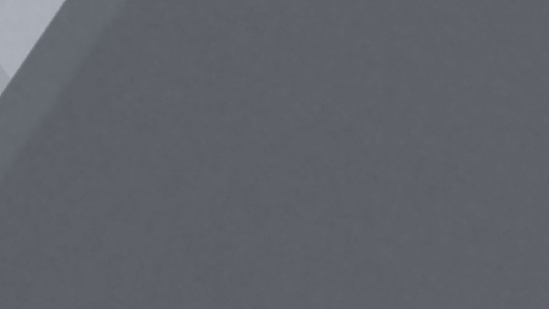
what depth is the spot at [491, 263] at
29.3 centimetres
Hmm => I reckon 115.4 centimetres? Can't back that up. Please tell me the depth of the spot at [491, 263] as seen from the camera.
29.3 centimetres
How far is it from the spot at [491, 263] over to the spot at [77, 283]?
6.7 centimetres
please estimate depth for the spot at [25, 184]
33.3 centimetres
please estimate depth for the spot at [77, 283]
32.8 centimetres
